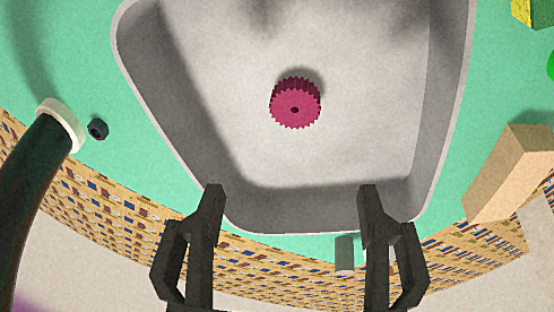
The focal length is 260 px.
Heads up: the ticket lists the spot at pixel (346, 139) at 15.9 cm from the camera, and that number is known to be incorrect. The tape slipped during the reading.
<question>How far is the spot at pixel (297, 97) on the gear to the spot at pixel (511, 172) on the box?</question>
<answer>It's about 23.9 cm.</answer>
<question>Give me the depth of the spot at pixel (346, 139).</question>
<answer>Depth: 23.8 cm.</answer>
